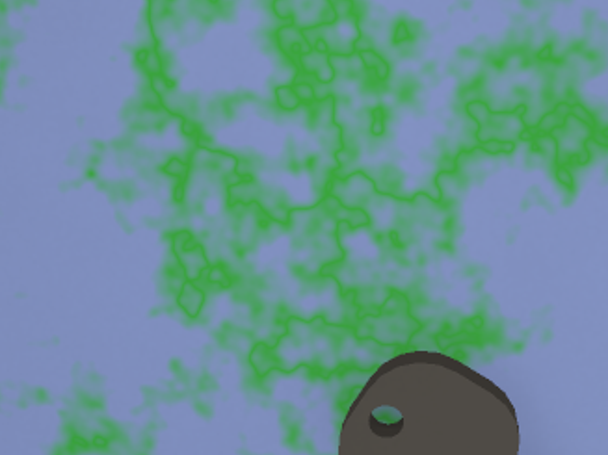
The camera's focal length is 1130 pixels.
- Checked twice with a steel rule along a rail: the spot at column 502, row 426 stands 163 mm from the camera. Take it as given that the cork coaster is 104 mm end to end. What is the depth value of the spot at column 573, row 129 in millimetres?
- 155 mm.
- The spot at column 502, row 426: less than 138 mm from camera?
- Nope.
